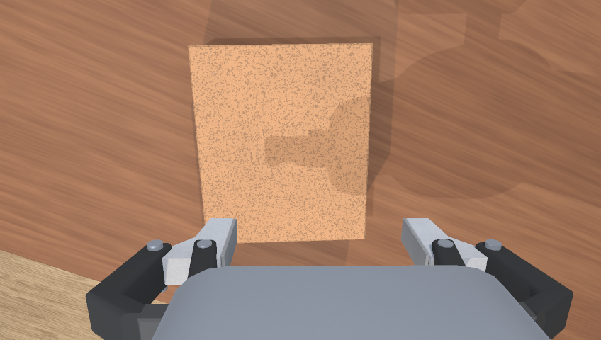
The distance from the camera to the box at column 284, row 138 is 24 cm.
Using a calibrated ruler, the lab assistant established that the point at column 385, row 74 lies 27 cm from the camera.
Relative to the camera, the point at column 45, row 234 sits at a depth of 29 cm.
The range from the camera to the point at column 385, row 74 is 27 cm.
